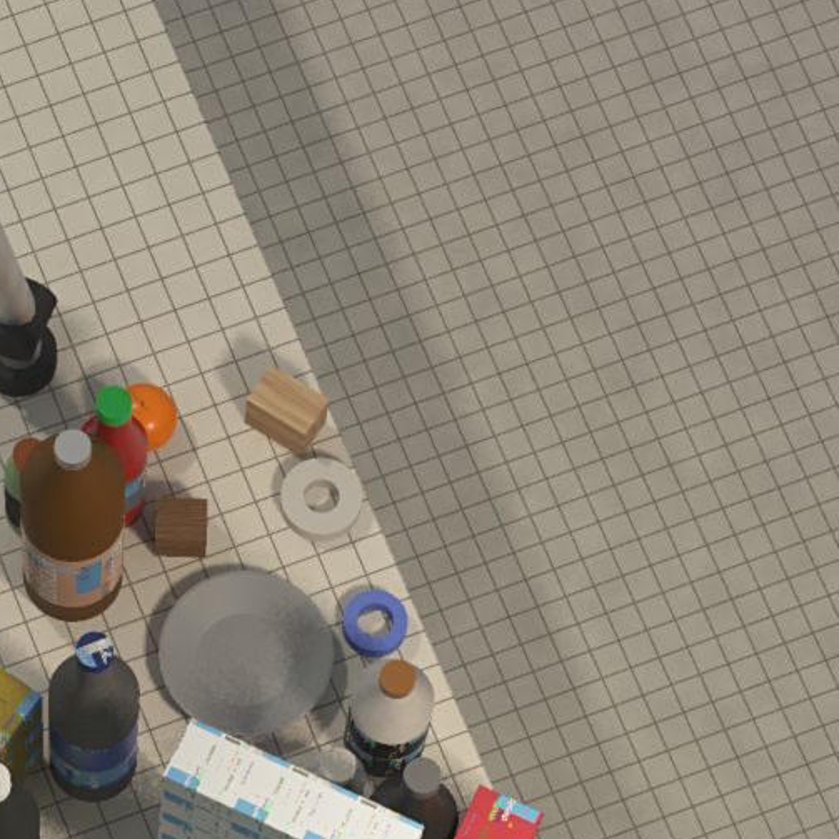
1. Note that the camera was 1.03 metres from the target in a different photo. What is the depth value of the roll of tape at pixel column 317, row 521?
3.9 metres.
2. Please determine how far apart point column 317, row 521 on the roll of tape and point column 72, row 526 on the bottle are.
0.32 metres.
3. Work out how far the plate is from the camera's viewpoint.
3.88 metres.
